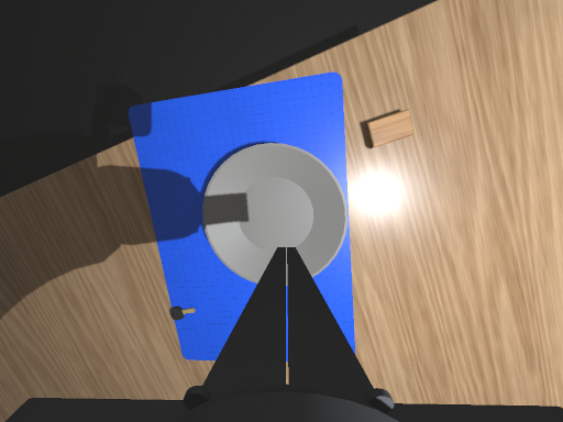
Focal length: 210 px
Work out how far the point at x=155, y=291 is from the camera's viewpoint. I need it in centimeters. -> 32
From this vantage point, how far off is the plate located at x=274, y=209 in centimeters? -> 26.8
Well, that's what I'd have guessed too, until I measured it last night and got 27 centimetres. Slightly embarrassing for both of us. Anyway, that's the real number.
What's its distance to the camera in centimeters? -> 27
